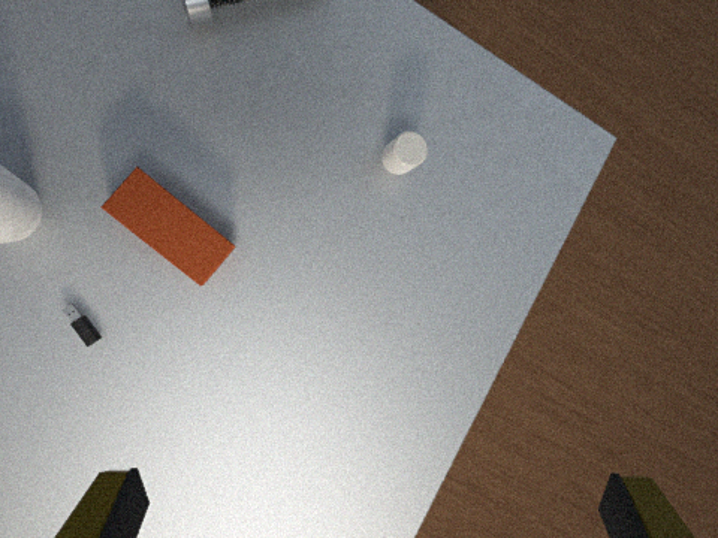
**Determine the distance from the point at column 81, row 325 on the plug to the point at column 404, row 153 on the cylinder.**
10.9 inches.

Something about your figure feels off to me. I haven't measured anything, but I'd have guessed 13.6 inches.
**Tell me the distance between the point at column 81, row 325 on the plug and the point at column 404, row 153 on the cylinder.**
10.9 inches.

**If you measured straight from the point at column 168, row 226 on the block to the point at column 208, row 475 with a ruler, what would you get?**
7.9 inches.

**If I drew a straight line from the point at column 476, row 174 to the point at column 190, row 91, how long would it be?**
9.7 inches.

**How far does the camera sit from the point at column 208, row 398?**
16.8 inches.

